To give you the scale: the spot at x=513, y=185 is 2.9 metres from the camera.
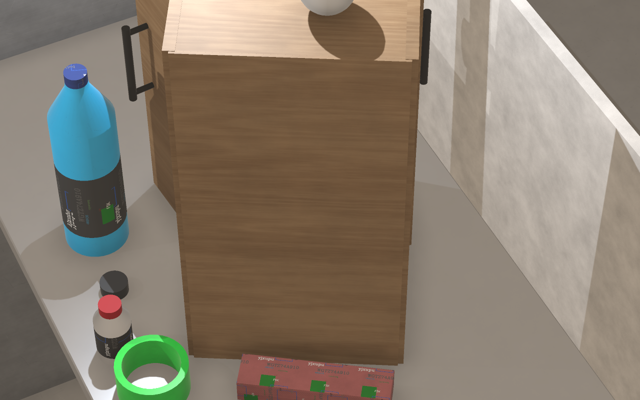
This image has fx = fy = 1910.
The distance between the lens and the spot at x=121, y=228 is 2.59 metres.
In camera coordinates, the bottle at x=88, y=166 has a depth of 2.47 metres.
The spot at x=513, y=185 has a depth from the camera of 2.9 metres.
